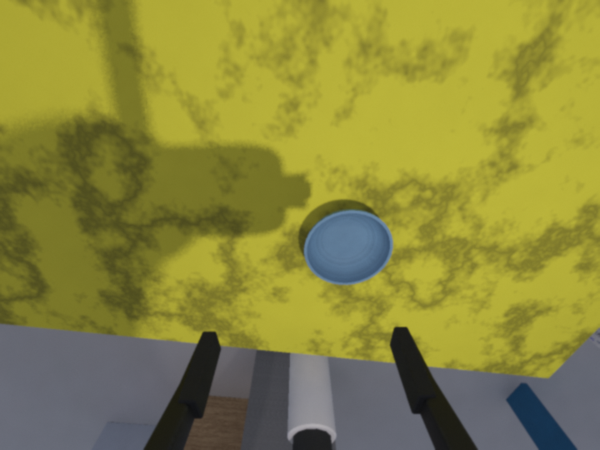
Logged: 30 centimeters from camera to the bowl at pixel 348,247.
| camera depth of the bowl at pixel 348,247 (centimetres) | 30 |
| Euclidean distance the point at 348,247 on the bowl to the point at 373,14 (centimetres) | 21 |
